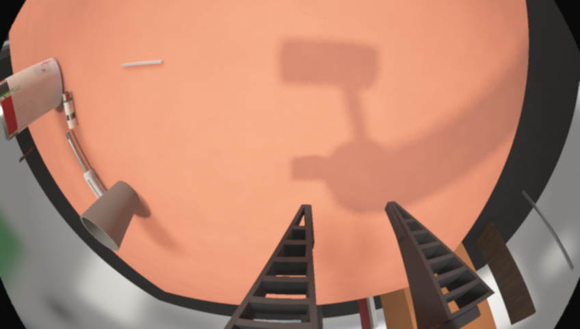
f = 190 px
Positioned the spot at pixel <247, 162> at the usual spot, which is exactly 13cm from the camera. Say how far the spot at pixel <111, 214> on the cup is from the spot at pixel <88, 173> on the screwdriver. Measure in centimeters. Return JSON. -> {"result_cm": 7.5}
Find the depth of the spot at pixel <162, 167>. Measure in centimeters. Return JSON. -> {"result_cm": 13.4}
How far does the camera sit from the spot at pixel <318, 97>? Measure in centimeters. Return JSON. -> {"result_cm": 10.4}
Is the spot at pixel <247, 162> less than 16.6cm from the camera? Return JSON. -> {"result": true}
